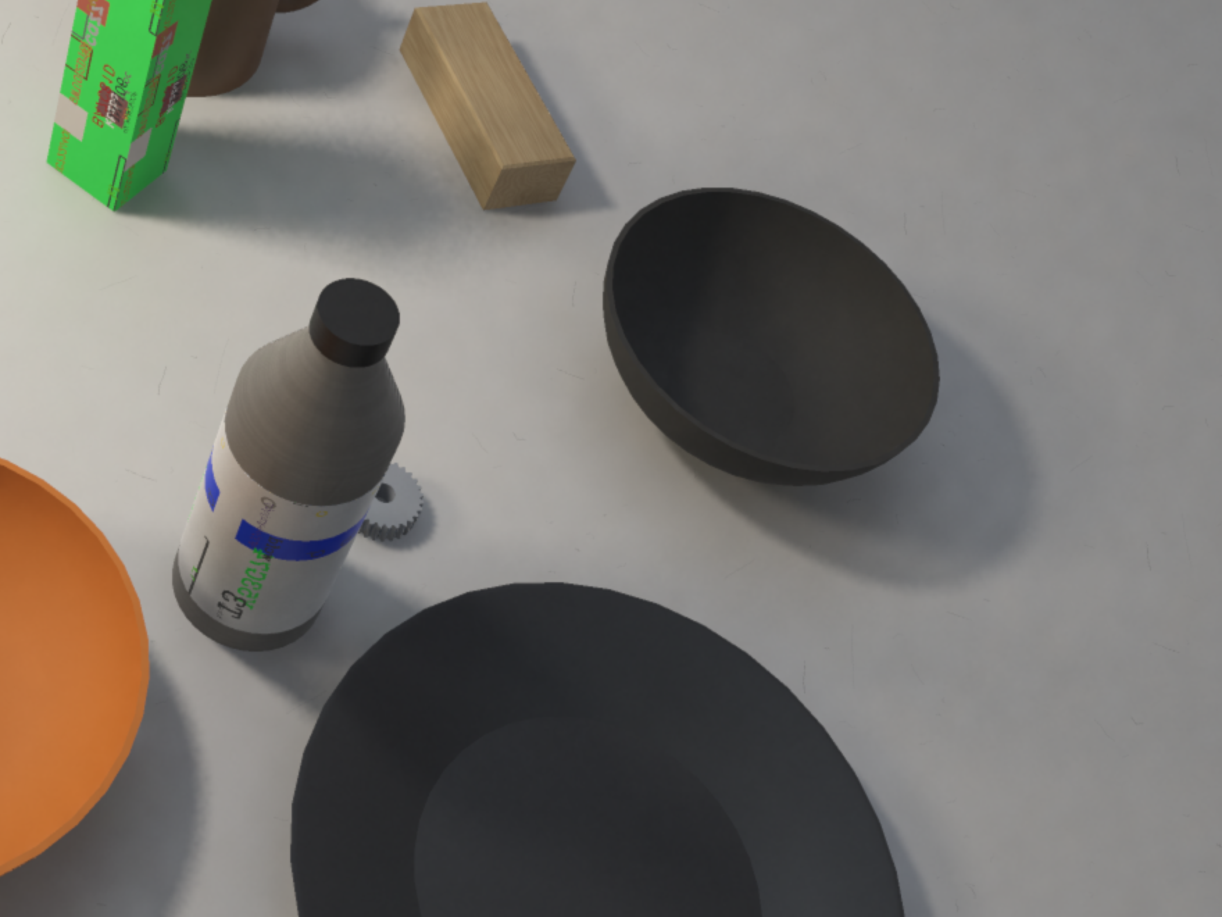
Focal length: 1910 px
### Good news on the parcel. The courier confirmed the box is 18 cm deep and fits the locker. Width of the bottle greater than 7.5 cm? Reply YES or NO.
NO

